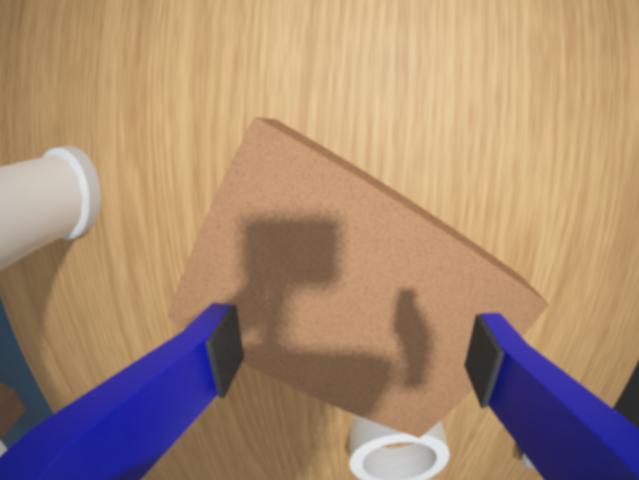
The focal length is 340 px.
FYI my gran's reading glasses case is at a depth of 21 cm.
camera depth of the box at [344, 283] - 21 cm.
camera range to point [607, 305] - 25 cm.
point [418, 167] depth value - 24 cm.
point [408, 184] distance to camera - 24 cm.
